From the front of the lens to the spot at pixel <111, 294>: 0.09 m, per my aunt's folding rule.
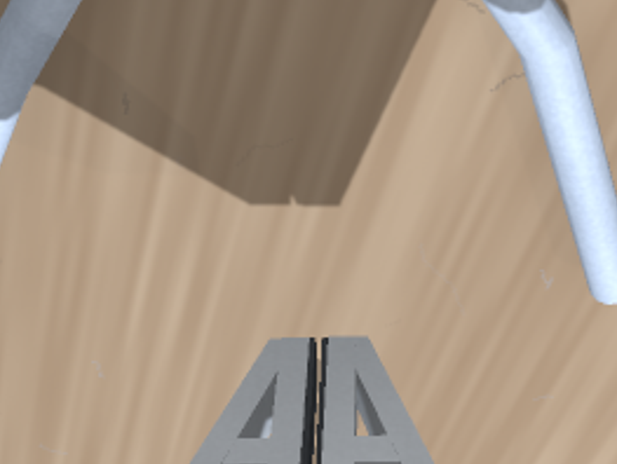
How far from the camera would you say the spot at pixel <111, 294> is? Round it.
0.09 m
